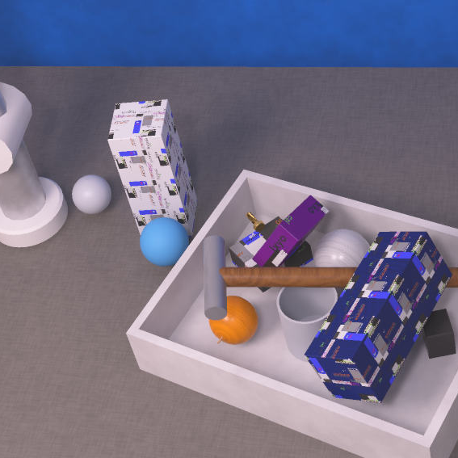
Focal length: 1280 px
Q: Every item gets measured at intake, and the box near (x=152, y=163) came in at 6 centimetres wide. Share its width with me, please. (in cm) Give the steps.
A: Physical span = 6.0 cm (as stated)
There's nothing to calculate: the width is 6.0 cm.
